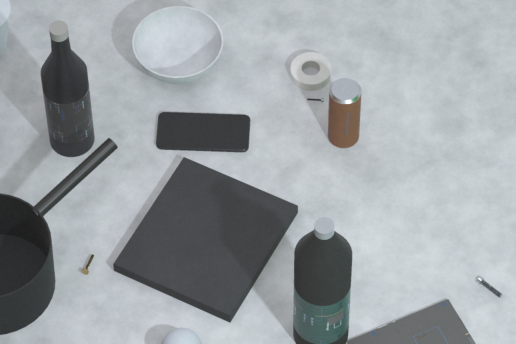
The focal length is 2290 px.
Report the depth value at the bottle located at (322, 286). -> About 11.3 feet
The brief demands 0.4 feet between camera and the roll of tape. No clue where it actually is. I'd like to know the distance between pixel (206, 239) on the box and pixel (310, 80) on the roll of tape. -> About 1.2 feet
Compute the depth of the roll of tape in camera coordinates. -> About 12.8 feet
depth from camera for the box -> About 12.2 feet
